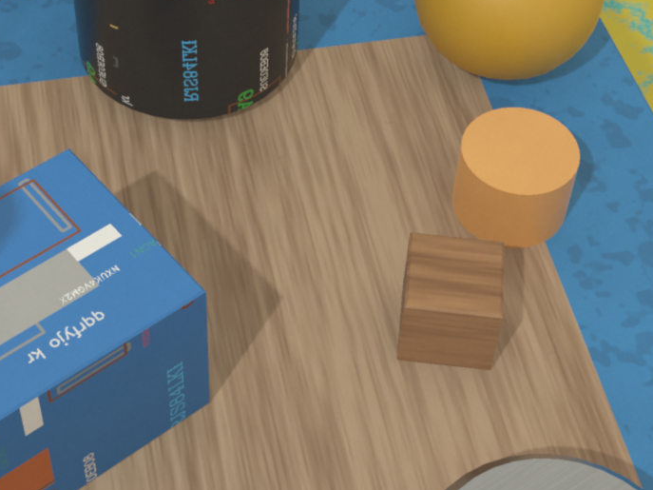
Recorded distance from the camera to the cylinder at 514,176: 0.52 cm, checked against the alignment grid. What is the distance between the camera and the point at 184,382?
about 0.468 m
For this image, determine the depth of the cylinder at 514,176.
It looks closer to 0.52 m, so I'd double-check that 0.52 cm.
